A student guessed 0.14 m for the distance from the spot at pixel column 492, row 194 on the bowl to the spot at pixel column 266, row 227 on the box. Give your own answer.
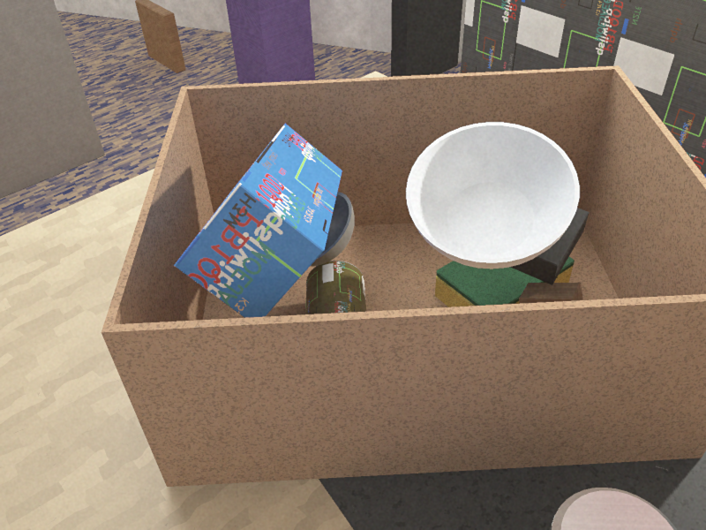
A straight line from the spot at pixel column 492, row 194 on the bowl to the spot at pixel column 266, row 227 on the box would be 0.203 m long.
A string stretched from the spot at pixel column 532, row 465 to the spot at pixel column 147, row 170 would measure 2.165 m.
